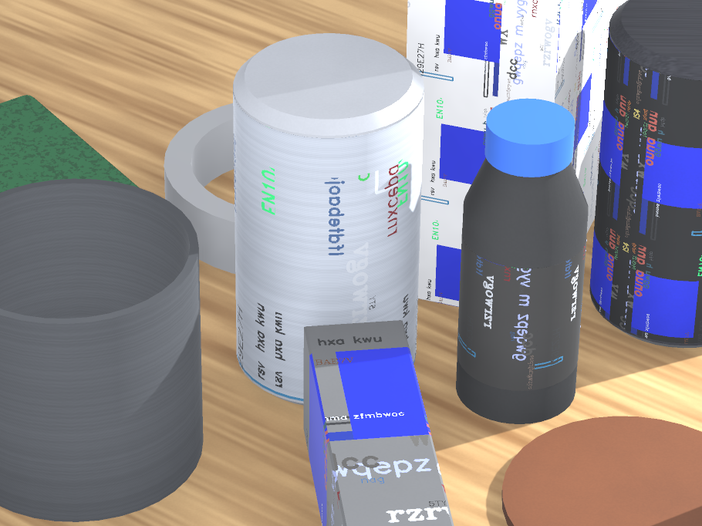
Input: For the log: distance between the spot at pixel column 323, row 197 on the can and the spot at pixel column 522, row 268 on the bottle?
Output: about 73mm
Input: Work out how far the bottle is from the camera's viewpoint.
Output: about 982mm
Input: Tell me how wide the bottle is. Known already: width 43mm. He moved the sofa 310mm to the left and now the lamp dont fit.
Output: 43mm
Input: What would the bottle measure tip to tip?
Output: about 121mm
